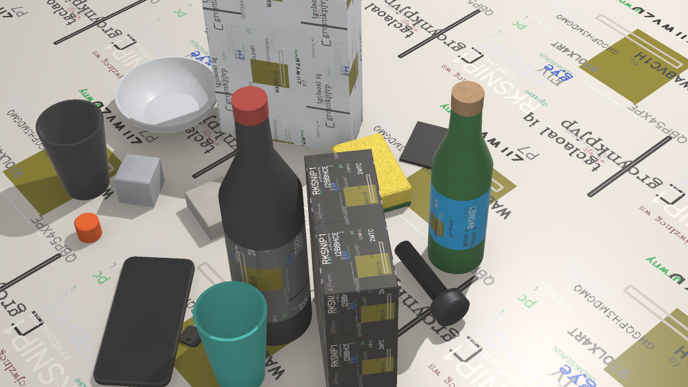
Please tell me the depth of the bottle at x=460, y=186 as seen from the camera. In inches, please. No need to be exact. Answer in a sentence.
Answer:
Relative to the camera, the bottle at x=460, y=186 sits at a depth of 42 inches.
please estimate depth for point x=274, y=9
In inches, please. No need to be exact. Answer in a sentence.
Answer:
The camera sees point x=274, y=9 at a depth of 46 inches.
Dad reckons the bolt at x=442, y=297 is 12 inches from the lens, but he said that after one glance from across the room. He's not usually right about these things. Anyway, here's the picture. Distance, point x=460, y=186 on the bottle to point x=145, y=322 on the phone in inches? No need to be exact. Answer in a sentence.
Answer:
The vector from point x=460, y=186 on the bottle to point x=145, y=322 on the phone has a length of 14 inches.
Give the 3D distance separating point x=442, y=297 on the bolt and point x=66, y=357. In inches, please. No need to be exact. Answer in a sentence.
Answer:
The vector from point x=442, y=297 on the bolt to point x=66, y=357 has a length of 15 inches.
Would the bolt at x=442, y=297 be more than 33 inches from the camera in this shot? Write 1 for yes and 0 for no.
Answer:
1
